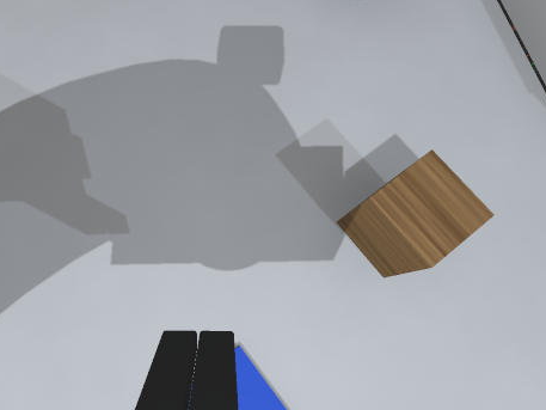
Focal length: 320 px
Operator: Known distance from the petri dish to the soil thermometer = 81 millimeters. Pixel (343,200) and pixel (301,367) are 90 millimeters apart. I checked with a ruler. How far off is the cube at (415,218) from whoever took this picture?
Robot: about 149 millimeters
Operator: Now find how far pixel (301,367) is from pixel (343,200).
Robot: 90 millimeters
